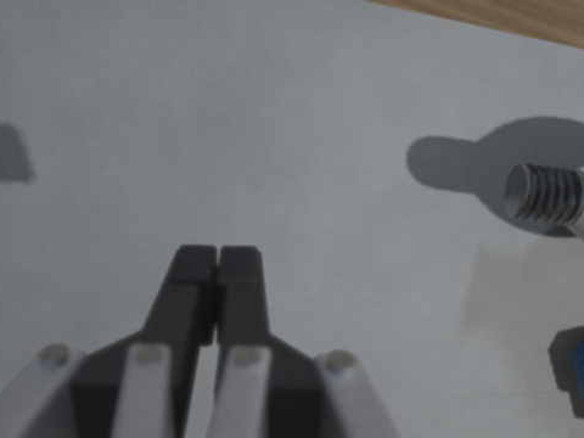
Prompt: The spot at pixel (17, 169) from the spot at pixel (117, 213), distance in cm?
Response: 3.9 centimetres

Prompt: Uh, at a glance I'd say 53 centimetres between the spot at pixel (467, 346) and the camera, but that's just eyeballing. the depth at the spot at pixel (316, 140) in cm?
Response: 18.5 centimetres

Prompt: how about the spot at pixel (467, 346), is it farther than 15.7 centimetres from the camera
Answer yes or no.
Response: yes

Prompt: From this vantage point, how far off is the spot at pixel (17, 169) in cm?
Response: 19.2 centimetres

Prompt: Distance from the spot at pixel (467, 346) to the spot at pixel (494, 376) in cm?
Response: 1.6 centimetres

